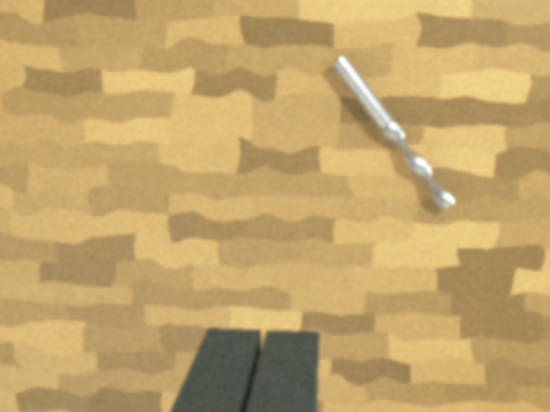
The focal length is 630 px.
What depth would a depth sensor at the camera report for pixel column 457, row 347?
34.7 centimeters.

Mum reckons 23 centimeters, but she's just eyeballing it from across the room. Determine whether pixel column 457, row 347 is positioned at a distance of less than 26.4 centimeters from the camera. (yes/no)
No.

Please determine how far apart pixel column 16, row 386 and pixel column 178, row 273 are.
11.8 centimeters.

